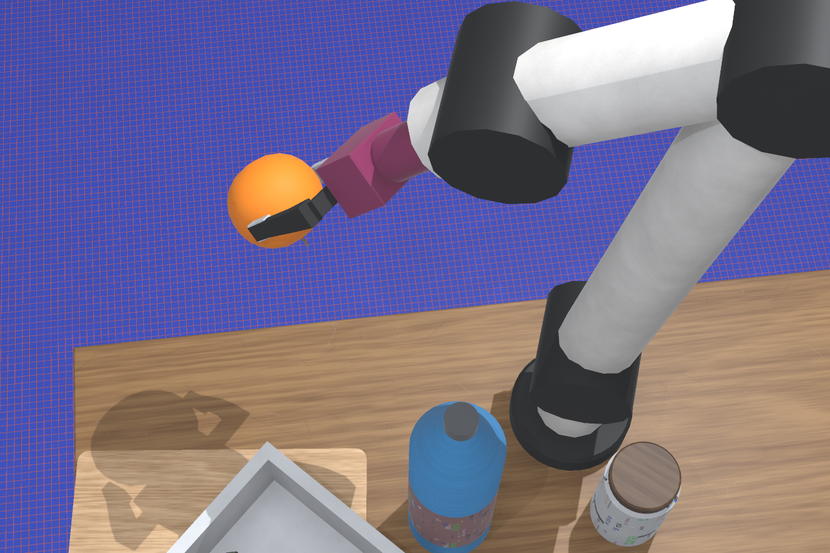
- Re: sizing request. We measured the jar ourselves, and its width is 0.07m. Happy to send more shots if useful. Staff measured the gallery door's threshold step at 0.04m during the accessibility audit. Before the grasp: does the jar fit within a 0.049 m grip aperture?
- No.
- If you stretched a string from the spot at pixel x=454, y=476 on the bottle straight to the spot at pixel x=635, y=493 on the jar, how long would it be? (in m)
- Approx. 0.209 m.
